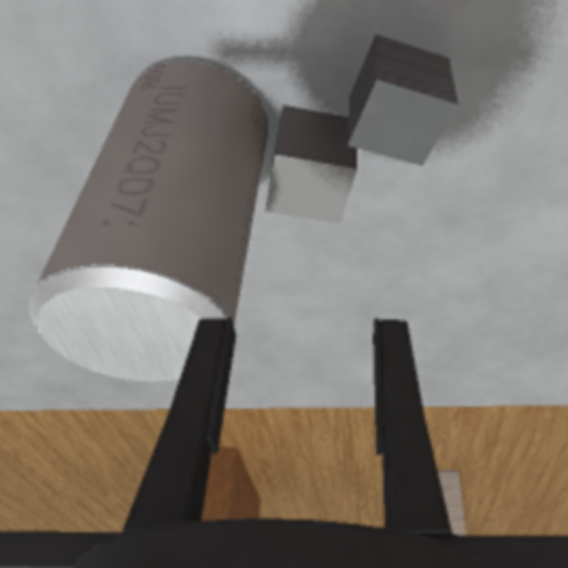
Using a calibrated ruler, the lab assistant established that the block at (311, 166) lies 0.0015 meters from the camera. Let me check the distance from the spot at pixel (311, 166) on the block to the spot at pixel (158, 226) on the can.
They're about 0.083 meters apart.
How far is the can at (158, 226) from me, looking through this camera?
Approximately 0.193 meters.
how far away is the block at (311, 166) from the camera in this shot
It looks closer to 0.25 meters, so I'd double-check that 0.0015 meters.
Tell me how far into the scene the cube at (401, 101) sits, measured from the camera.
Depth: 0.219 meters.
